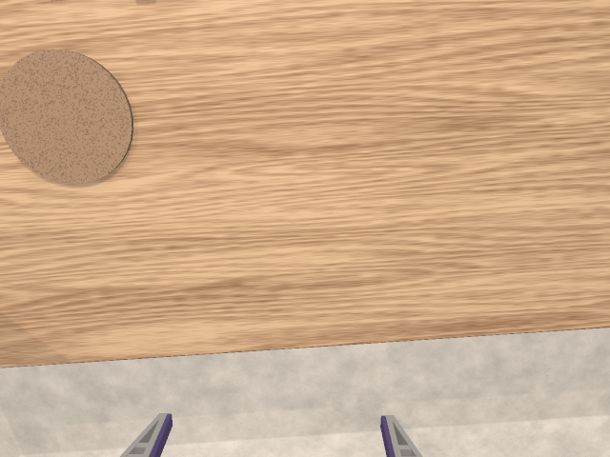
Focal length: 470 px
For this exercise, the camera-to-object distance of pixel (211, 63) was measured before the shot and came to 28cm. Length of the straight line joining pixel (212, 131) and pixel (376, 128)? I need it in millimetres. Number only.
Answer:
102
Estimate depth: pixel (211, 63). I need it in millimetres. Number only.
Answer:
280
